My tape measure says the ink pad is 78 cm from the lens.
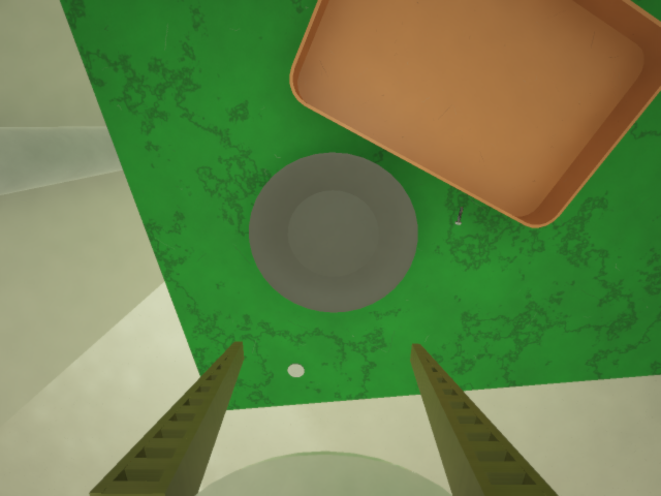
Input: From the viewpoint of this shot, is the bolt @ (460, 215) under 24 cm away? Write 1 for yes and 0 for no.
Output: 0
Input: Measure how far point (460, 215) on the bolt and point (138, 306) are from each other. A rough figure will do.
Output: Roughly 120 cm
